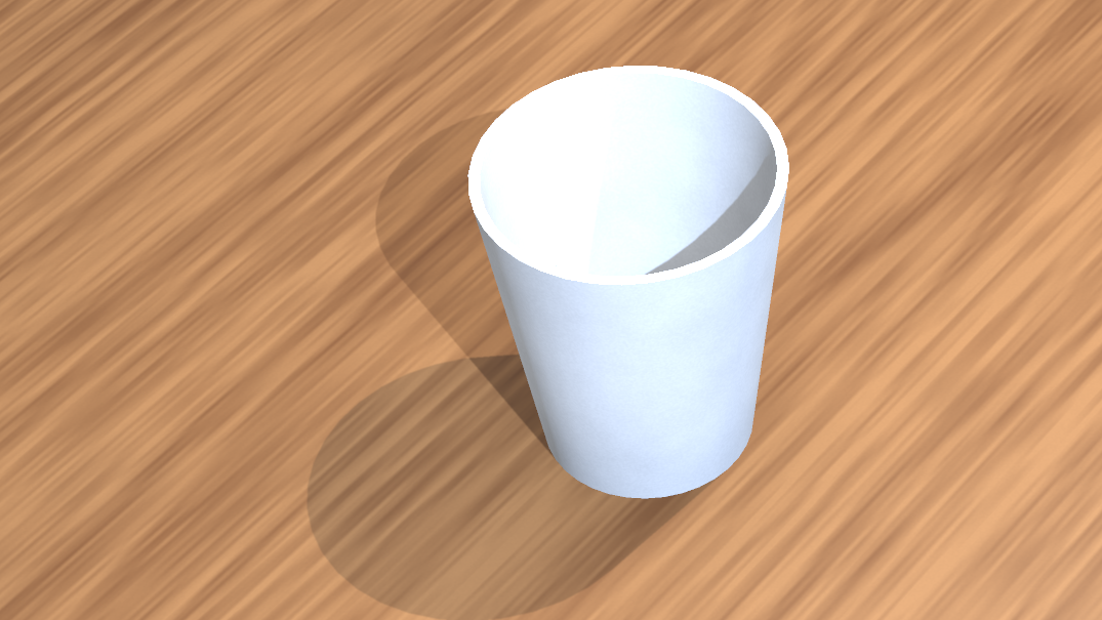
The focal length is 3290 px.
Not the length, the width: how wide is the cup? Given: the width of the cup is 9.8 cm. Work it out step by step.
Real size = 9.8 cm (as stated)
So the width is 9.8 cm.
